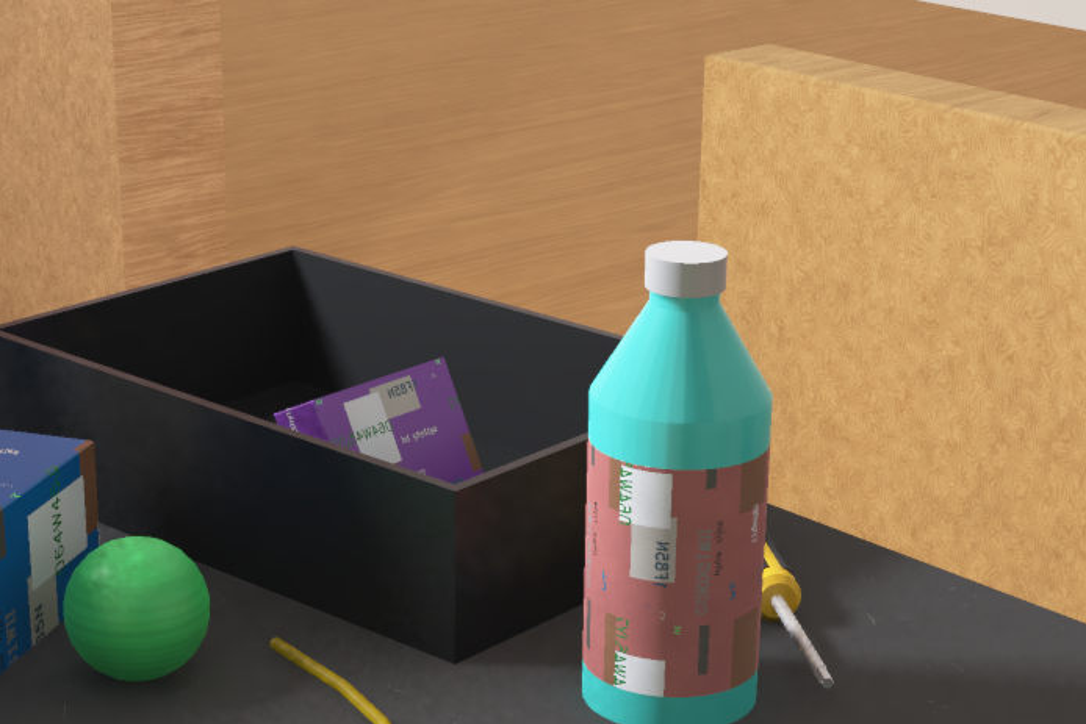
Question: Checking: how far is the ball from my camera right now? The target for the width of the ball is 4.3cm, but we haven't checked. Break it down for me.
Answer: Physical size ≈ 5.5 cm
Edges: (63, 609), (208, 609)
Size in pixels = 208 - 63 = 145 px
Focal length ≈ 2400 px
Distance from the camera = focal length · physical size / size in pixels = 2400 · 5.5 / 145 = 91.0 cm
